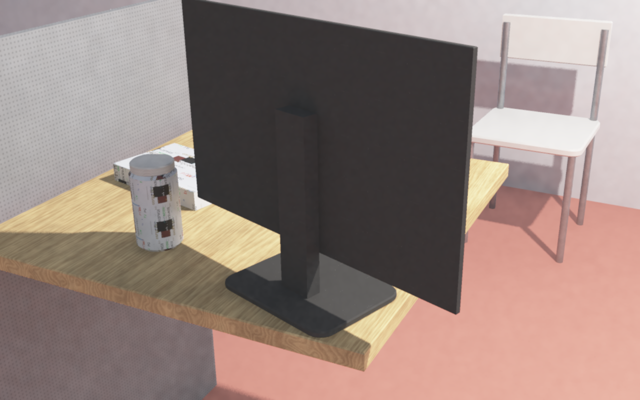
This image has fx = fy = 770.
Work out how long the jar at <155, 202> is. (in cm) 15.9
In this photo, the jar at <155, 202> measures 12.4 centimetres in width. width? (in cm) 12.4
